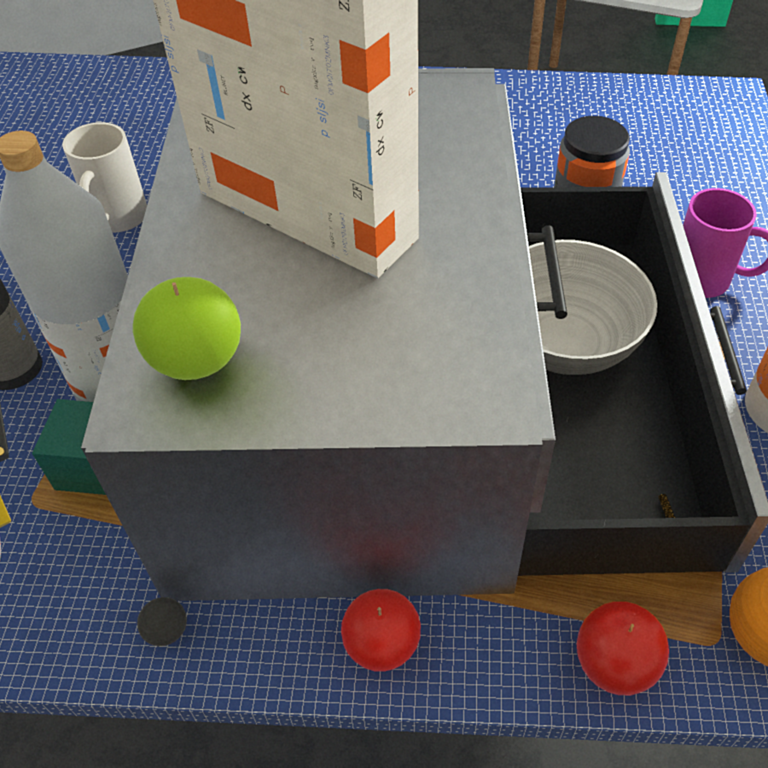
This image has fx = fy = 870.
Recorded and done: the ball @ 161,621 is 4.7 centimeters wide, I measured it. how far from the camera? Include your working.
Physical size = 4.7 cm (given)
Opposite edges: (144, 639), (179, 604)
Size in pixels = sqrt((179 - 144)**2 + (639 - 604)**2) = 49 px
Depth = focal length * physical size / size in pixels = 870 * 4.7 / 49 = 83.4 cm
